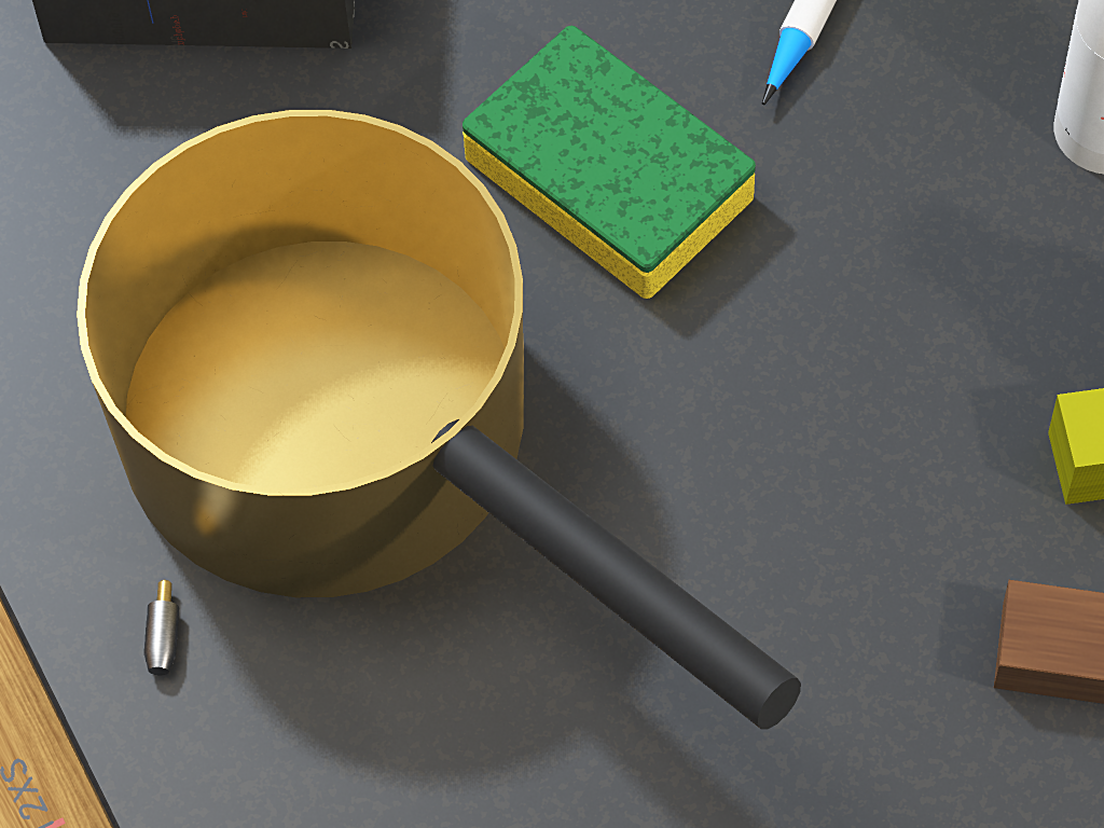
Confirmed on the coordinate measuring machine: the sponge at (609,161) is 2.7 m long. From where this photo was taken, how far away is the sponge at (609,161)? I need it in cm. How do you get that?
2.7 m can't be right, so I'll go by the picture.
True size ≈ 10.9 cm
Endpoints: (508, 80), (711, 239)
Size in pixels = √((711 − 508)² + (239 − 80)²) = 258 px
Focal length ≈ 3260 px
Depth = focal length × true size ÷ size in pixels = 3260 × 10.9 ÷ 258 = 137.7 cm
